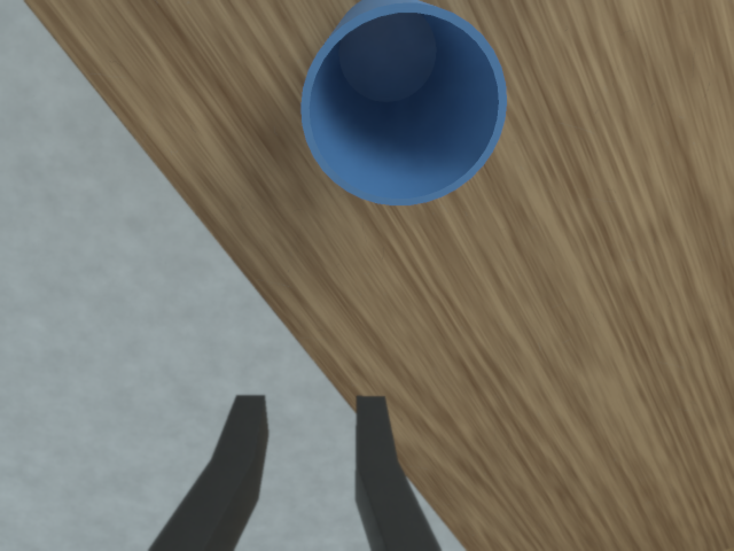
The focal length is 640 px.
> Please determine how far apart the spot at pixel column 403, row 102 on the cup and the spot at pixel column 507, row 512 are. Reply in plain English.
Somewhere around 33.8 centimetres.
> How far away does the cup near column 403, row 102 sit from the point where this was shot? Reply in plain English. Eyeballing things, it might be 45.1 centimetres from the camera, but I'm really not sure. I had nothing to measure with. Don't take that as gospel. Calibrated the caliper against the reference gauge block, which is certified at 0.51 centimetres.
Roughly 31.3 centimetres from the viewpoint.
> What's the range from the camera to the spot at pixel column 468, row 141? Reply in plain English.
The depth is 25.5 centimetres.
